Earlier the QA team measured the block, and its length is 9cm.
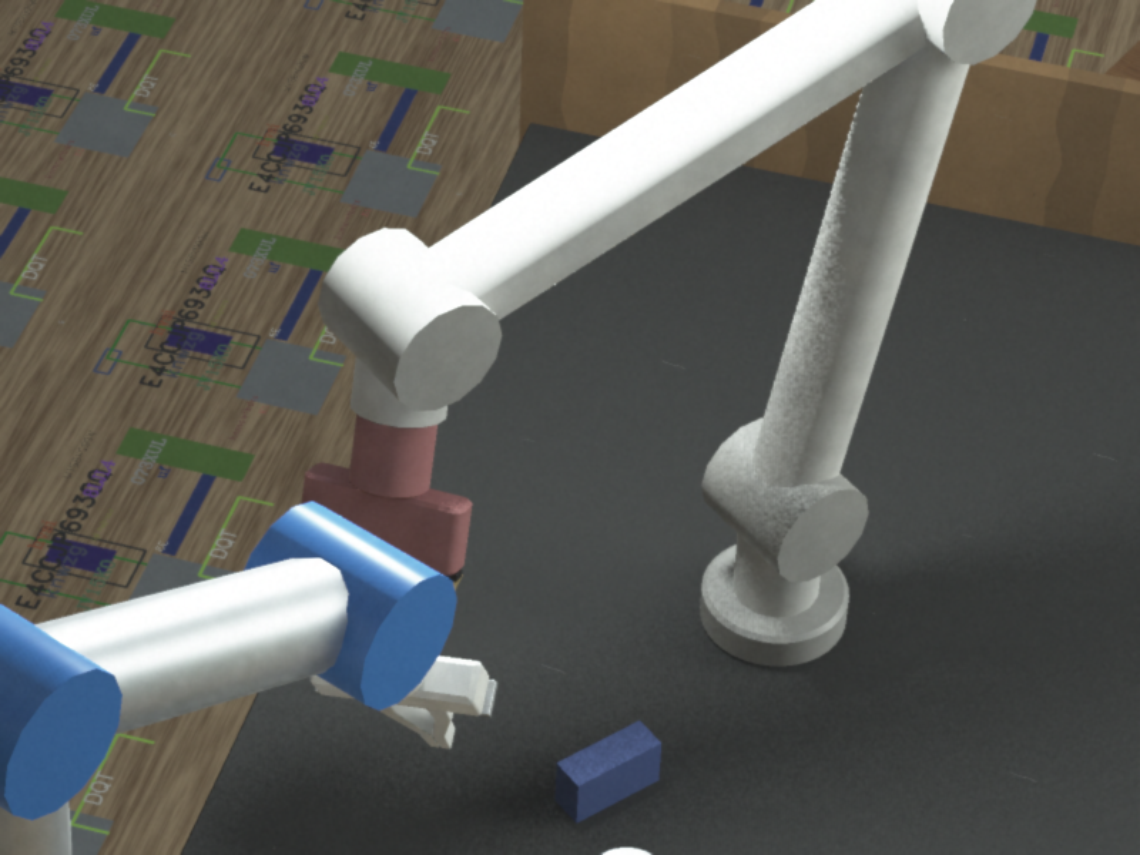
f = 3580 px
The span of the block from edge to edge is 5cm.
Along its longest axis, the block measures 9cm.
